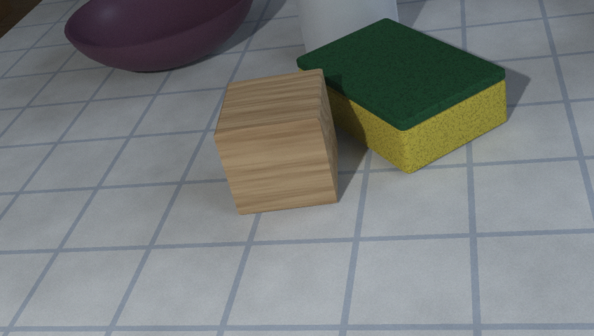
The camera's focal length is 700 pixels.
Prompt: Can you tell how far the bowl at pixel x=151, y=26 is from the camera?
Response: Roughly 59.1 centimetres.

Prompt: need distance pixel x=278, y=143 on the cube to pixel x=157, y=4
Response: Straight line: 31.2 centimetres.

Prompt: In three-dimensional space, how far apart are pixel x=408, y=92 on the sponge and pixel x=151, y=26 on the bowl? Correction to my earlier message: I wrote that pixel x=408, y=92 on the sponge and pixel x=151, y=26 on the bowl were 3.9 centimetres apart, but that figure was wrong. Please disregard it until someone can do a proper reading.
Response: About 29.9 centimetres.

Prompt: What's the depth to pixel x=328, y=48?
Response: Its depth is about 42.8 centimetres.

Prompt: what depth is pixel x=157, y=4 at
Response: Somewhere near 59.9 centimetres.

